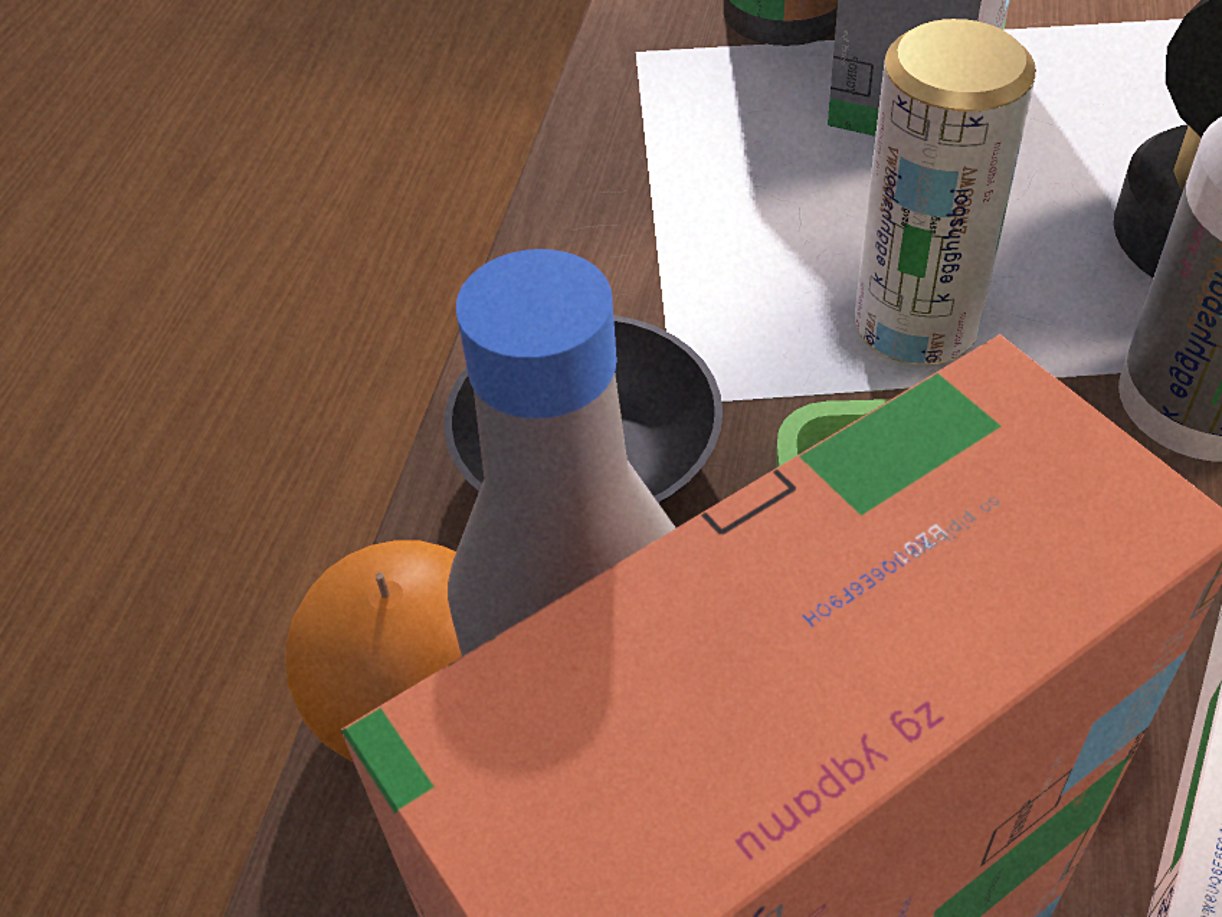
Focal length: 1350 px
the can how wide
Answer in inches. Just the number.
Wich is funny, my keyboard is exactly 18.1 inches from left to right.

2

